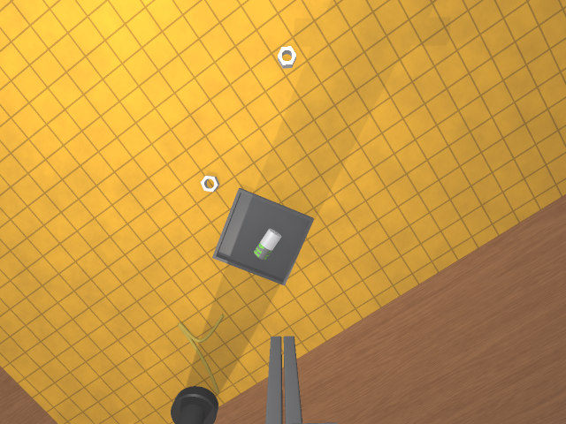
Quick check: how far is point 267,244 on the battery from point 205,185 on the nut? About 145 mm.
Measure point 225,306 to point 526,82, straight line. About 644 mm.
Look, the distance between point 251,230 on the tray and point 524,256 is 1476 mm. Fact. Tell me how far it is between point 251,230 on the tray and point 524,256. 1476 mm.
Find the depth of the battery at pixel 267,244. About 375 mm.
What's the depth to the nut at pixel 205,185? About 378 mm.
